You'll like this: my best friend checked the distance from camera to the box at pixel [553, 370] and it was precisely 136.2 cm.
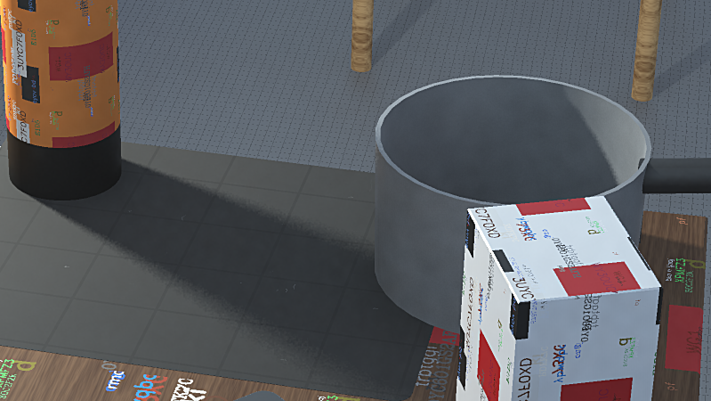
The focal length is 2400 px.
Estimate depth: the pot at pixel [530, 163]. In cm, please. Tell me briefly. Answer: The distance between the lens and the pot at pixel [530, 163] is 182.2 cm.
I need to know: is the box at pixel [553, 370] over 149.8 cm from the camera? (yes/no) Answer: no
